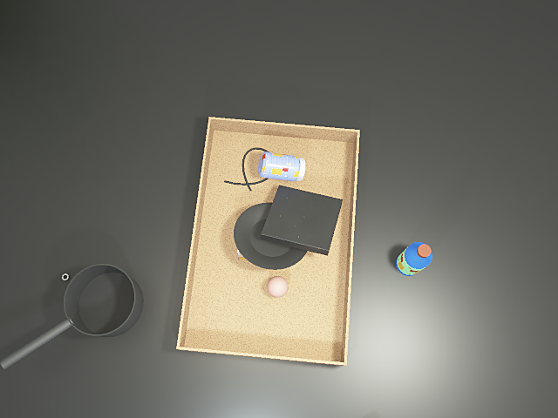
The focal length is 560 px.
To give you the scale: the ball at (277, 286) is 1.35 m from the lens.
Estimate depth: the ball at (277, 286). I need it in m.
1.35 m
